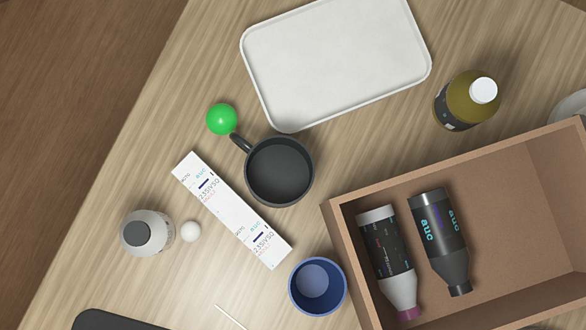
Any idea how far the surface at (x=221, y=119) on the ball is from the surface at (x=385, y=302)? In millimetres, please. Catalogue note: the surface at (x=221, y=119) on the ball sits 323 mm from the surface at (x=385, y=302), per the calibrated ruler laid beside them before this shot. Straight line: 323 mm.
